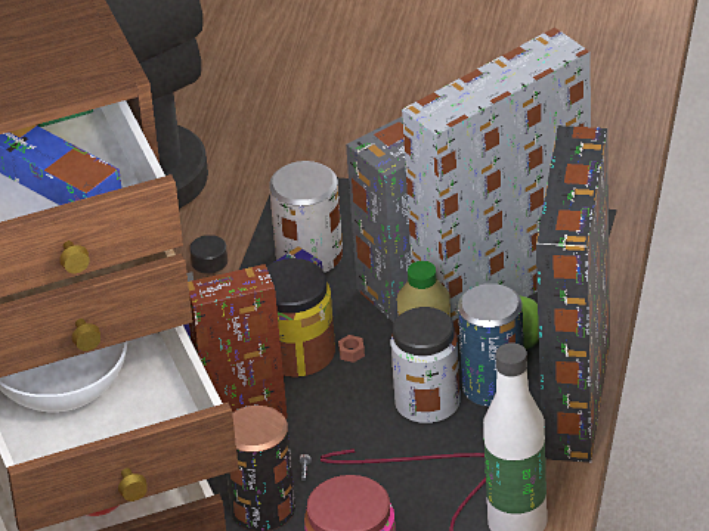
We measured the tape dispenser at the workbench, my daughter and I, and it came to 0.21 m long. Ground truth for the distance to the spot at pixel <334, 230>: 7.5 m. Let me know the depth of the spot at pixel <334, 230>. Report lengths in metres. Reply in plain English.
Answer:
Depth: 7.5 m.
